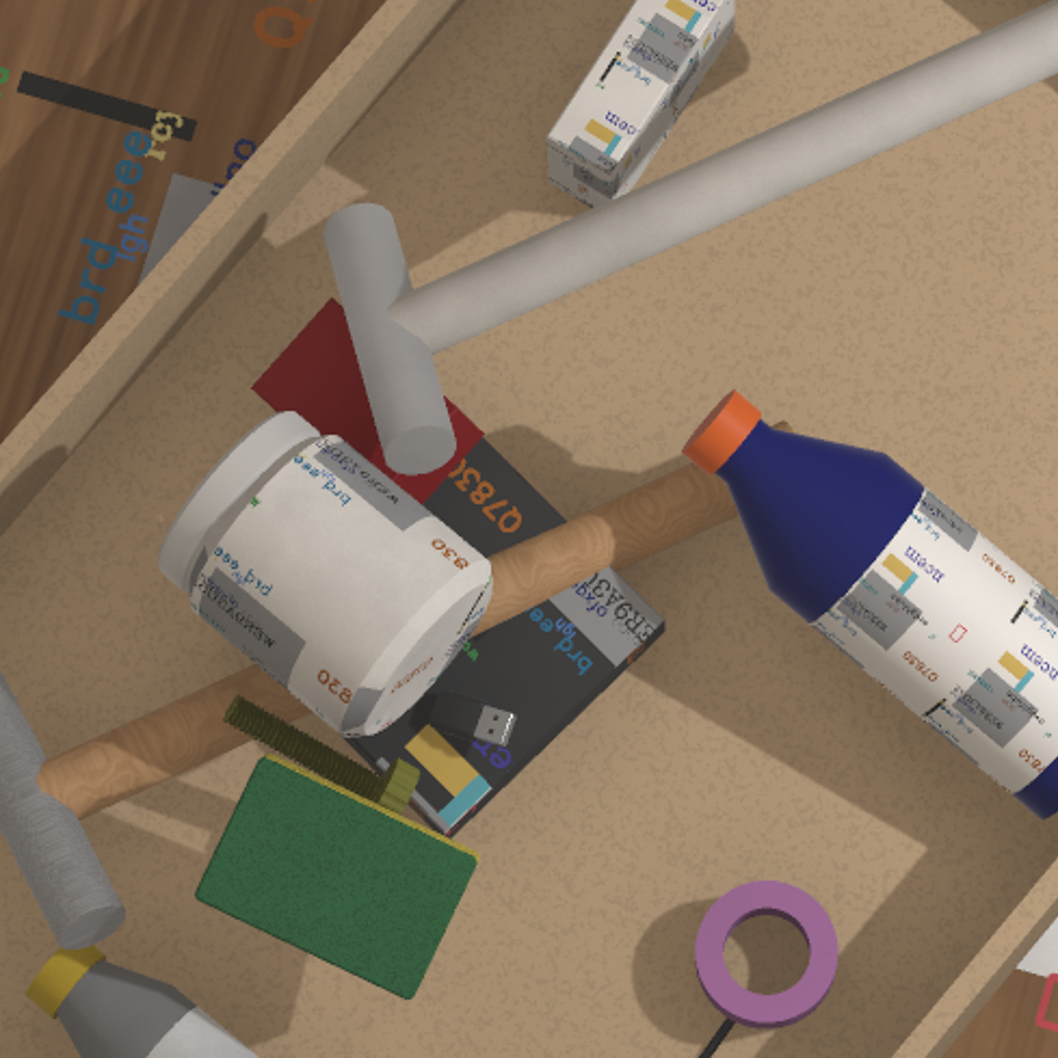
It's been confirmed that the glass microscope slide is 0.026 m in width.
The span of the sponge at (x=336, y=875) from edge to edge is 0.06 m.
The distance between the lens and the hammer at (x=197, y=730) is 3.17 m.
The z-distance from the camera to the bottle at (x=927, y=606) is 3.15 m.
